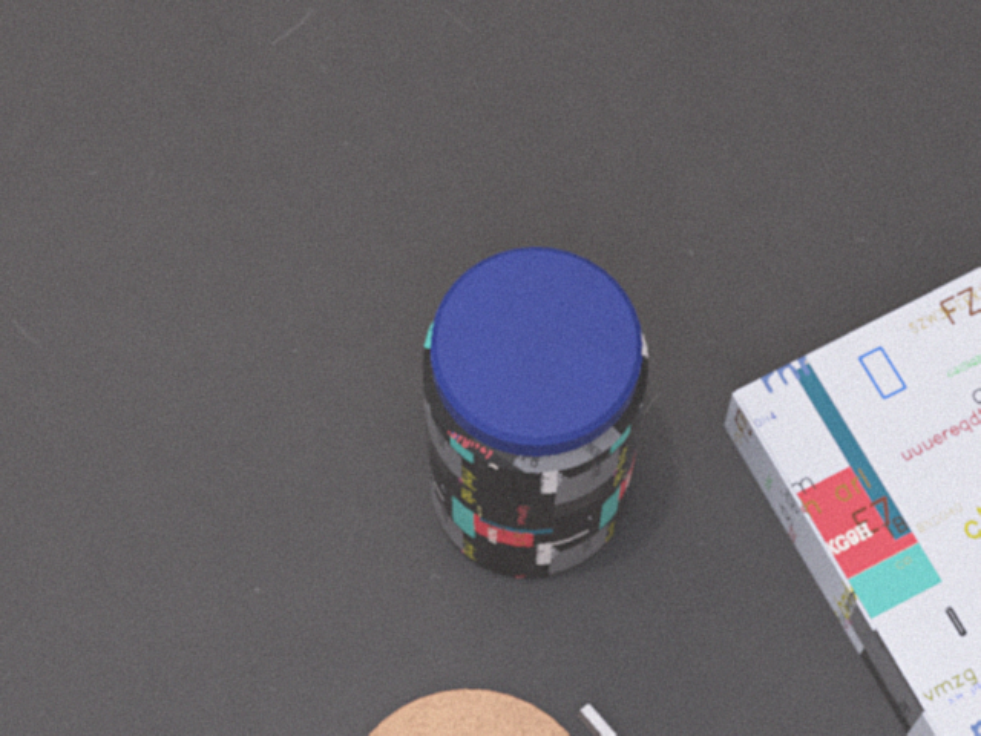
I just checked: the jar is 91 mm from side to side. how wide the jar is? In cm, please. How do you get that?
True span ~ 9.1 cm (as stated)
There's nothing to calculate: the width is 9.1 cm.
